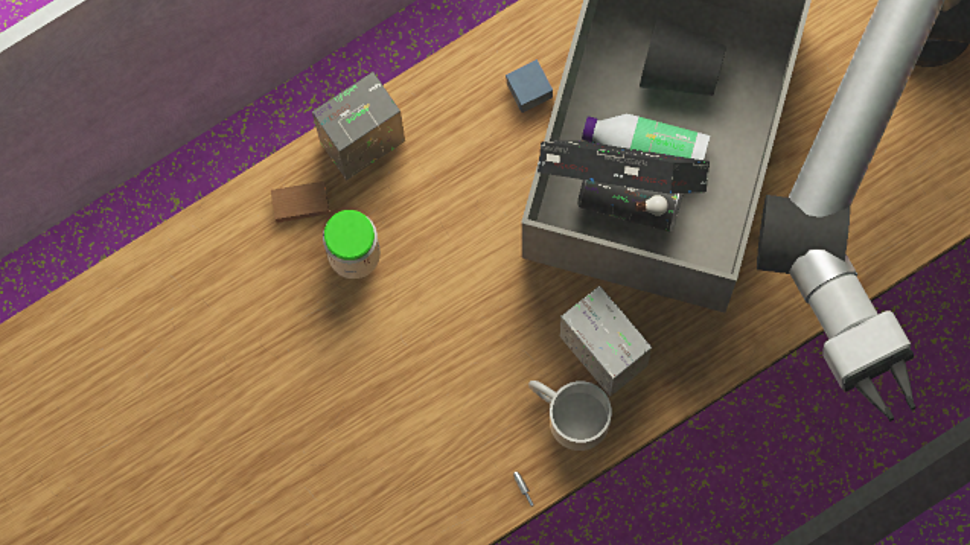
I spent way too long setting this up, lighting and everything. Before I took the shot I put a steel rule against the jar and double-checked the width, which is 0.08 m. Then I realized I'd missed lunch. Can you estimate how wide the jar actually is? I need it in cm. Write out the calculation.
Real size = 8.0 cm (your figure)
Answer: 8.0 cm
